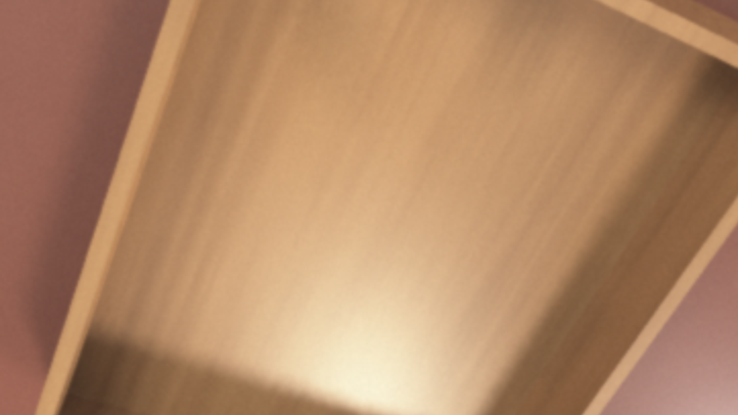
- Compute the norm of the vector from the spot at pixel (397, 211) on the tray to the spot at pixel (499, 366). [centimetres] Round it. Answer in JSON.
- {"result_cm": 5}
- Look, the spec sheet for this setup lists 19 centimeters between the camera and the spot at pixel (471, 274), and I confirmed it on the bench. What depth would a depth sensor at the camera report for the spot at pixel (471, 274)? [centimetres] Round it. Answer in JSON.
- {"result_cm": 19}
